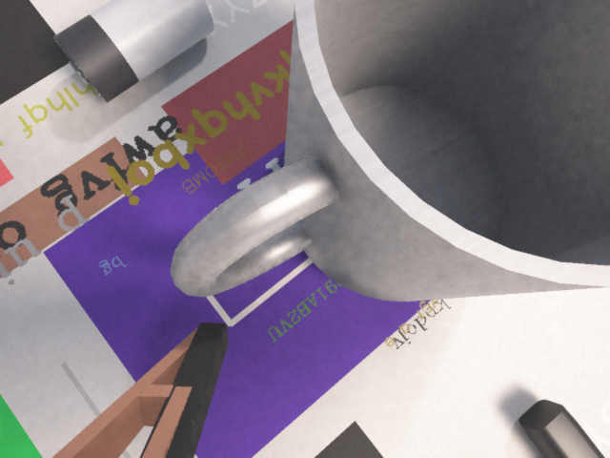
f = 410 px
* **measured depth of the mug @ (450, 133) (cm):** 16.4
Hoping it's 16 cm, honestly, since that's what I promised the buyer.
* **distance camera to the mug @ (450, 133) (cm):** 16.4
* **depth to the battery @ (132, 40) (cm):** 14.1
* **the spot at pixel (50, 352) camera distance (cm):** 14.2
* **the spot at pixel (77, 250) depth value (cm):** 14.9
